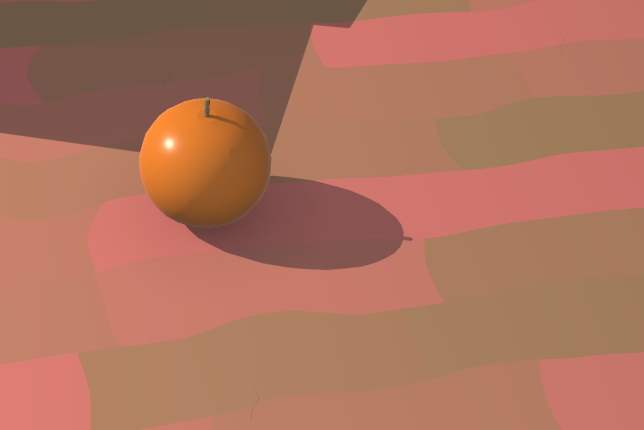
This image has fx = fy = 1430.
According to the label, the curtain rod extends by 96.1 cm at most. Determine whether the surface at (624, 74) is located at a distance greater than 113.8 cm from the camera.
no
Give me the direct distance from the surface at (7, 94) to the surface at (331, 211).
19.1 cm
